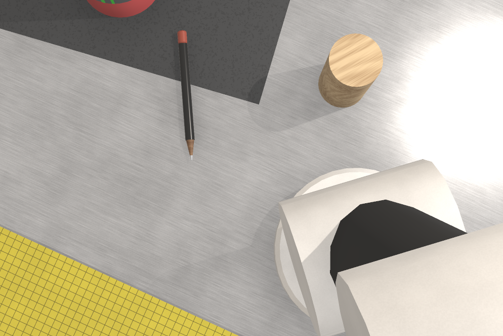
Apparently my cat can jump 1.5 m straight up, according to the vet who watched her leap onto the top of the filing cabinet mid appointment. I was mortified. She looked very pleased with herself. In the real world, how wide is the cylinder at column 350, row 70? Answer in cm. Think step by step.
Depth ≈ 64.6 cm
Edges: (326, 60), (373, 81)
Span in the image = √((373 - 326)² + (81 - 60)²) = 51 px
Focal length ≈ 820 px
Actual span = depth · span in the image / focal length = 64.6 · 51 / 820 = 4.0 cm
